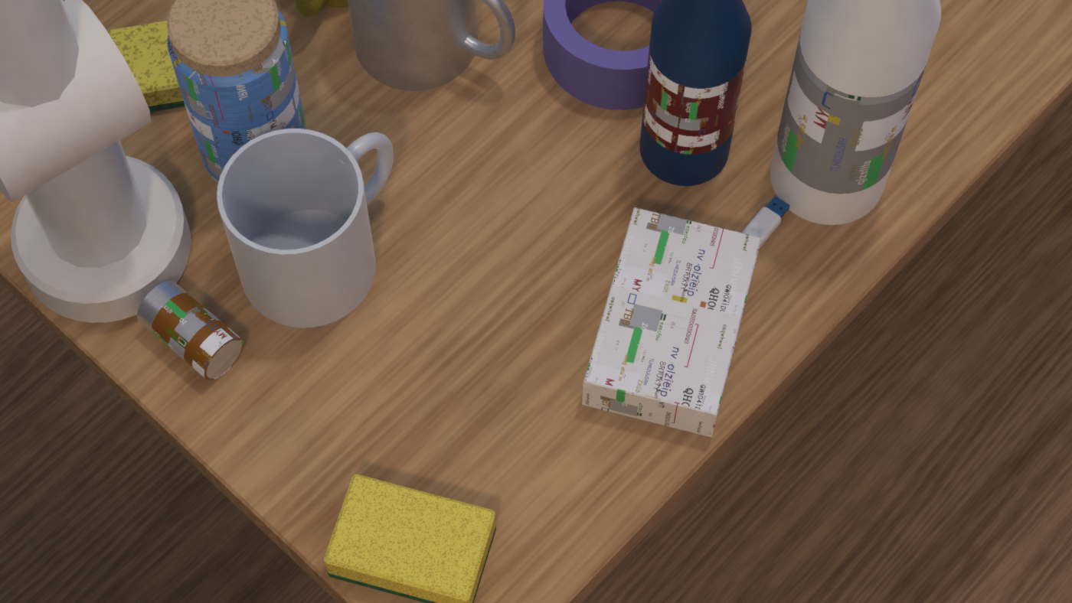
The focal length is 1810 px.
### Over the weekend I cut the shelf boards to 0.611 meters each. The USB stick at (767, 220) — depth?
1.176 meters.

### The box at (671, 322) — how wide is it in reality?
0.082 meters.

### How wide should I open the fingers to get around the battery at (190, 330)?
0.032 meters.

